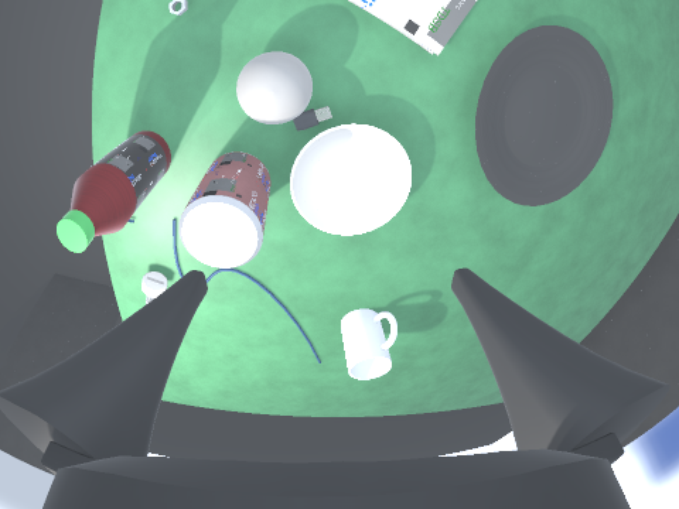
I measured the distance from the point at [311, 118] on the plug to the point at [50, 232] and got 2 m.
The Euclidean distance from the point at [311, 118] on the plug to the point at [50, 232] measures 2 m.
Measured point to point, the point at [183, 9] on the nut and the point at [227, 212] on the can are 0.258 m apart.
